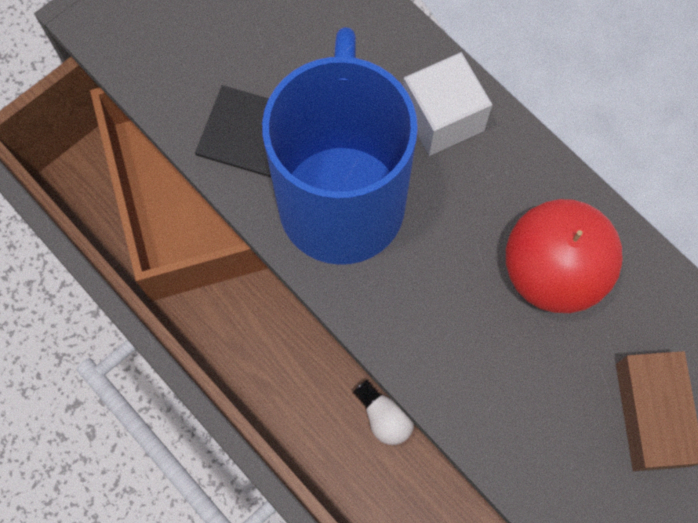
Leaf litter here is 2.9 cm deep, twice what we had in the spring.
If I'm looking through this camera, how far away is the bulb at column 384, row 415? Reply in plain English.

The depth is 58.1 cm.

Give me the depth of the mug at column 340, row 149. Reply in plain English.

54.3 cm, roughly.

